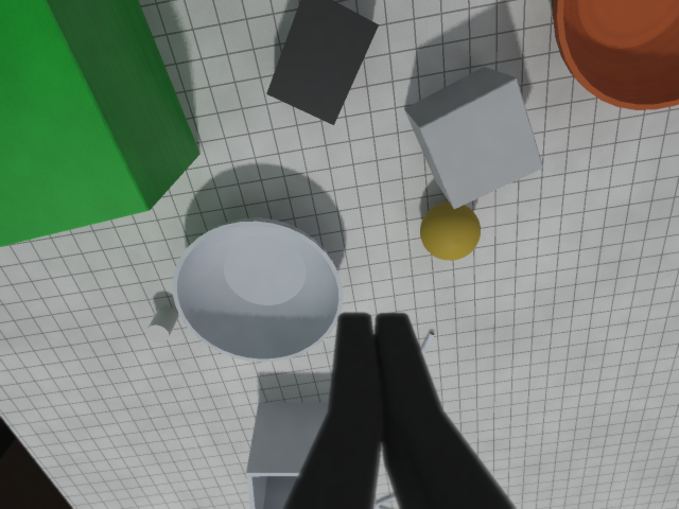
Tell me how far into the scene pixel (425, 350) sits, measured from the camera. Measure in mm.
366

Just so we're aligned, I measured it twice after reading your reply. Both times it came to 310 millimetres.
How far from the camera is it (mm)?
310

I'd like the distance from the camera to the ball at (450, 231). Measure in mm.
234

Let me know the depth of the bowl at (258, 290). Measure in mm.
282

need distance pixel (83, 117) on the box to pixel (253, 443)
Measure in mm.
236

